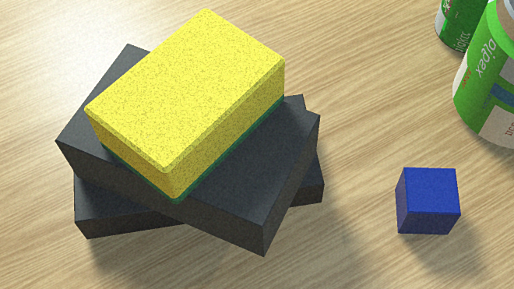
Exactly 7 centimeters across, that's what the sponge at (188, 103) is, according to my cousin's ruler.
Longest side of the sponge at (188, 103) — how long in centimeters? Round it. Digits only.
10
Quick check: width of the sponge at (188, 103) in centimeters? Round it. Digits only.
7
